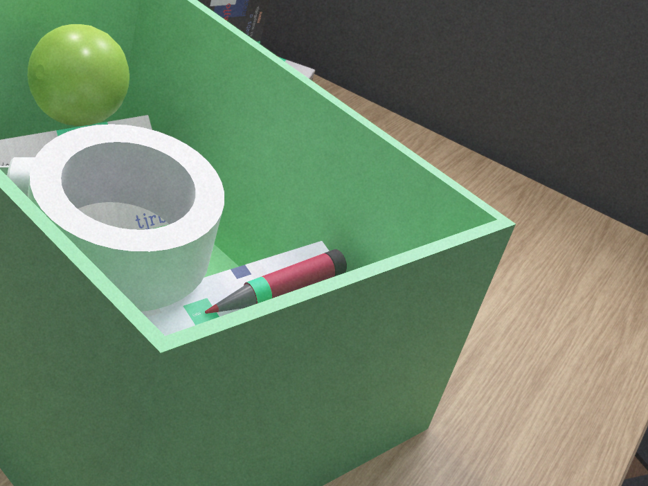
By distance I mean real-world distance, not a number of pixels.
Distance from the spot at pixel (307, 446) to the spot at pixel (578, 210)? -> 54 centimeters.
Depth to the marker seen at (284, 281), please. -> 62.2 centimeters.
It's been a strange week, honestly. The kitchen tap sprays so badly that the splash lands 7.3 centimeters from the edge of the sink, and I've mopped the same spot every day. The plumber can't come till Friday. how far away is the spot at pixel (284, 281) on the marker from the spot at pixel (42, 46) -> 24.8 centimeters.
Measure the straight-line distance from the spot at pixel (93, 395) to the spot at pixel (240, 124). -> 31.8 centimeters.
